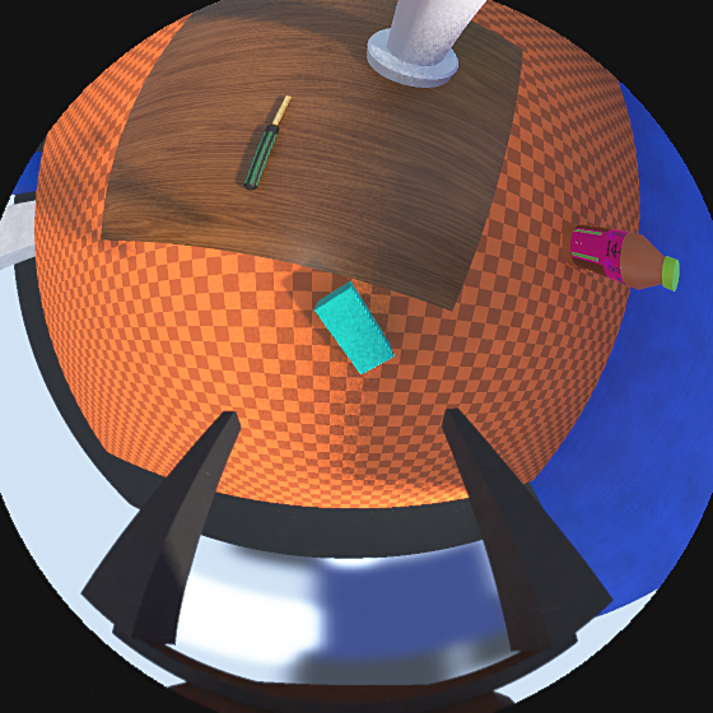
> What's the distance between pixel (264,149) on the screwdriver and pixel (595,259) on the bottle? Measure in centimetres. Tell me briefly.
I get 34 cm.
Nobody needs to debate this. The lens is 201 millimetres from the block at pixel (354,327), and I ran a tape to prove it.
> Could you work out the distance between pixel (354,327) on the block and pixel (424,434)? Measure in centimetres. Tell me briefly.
It comes to 19.9 cm.
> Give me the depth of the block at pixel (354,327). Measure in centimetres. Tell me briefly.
You said it's 20.1 cm.
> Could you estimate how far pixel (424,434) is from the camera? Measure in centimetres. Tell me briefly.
The camera is 31.1 cm from pixel (424,434).
